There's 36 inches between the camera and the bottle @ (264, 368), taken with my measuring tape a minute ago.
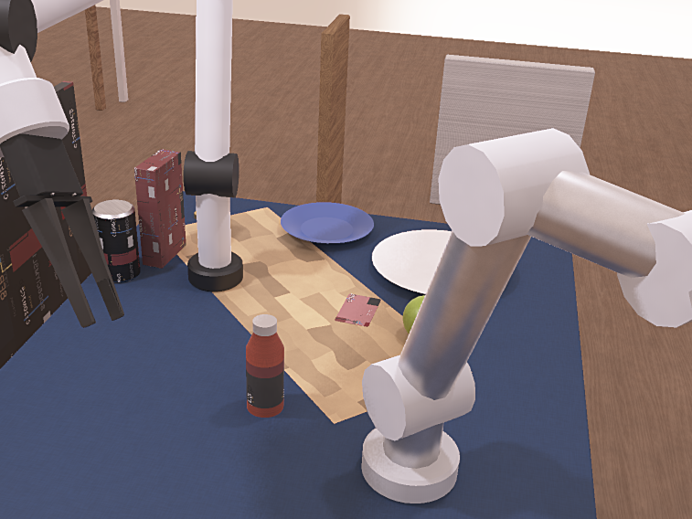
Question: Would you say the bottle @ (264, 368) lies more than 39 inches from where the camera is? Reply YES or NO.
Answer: NO

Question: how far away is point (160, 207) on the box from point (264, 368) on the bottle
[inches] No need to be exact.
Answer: 15 inches

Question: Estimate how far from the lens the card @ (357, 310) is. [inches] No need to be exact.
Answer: 46 inches

